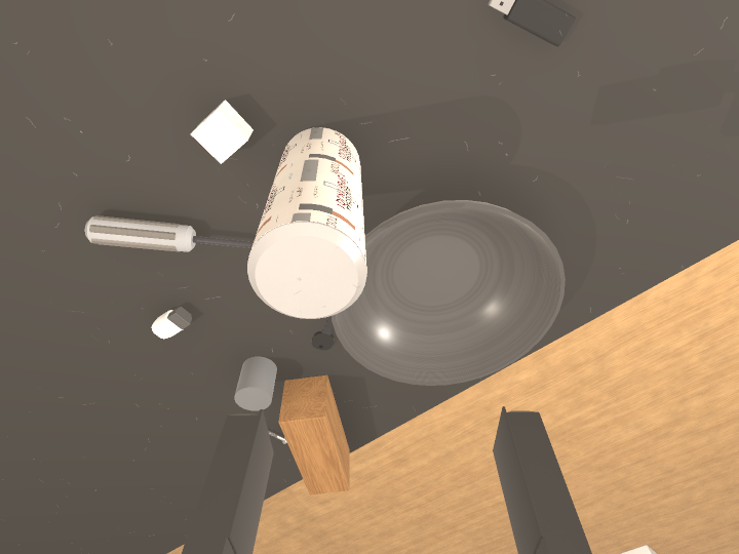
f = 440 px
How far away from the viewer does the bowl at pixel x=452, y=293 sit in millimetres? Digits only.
368
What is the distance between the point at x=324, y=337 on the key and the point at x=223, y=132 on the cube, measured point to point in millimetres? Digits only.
196
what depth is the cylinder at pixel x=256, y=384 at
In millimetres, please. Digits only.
382
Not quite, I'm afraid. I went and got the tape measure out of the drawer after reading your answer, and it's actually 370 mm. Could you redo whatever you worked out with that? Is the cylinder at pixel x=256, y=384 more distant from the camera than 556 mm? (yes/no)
No
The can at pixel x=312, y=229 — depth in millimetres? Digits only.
175
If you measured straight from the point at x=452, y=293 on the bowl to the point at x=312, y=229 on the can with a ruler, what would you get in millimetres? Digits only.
205
